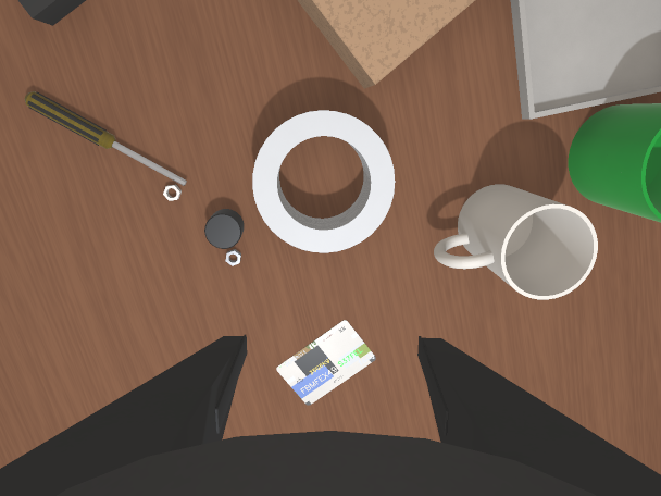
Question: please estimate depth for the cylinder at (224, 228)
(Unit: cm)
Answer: Around 43.9 centimeters.

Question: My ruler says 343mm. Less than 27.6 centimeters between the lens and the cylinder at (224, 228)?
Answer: No.

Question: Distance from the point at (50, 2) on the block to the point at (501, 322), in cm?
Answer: Around 37 centimeters.

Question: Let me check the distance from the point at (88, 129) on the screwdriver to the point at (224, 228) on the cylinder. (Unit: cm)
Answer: Around 10.7 centimeters.

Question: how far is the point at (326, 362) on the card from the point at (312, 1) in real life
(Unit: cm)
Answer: Around 25.1 centimeters.

